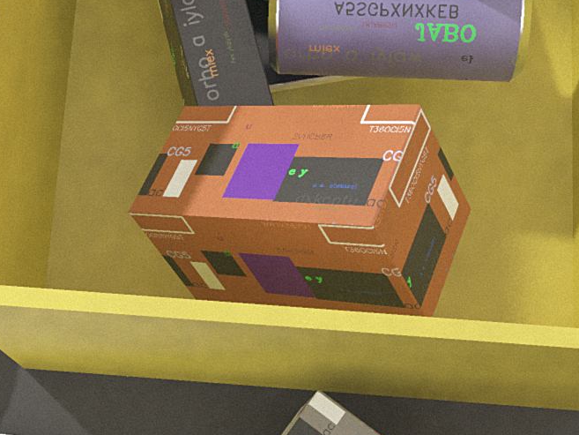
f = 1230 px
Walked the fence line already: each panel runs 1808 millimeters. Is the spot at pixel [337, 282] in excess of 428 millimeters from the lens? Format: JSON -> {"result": true}
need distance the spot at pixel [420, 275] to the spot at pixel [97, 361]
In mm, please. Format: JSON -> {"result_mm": 177}
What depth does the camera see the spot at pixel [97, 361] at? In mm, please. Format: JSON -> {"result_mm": 597}
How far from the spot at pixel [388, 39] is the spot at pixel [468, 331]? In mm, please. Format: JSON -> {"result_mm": 181}
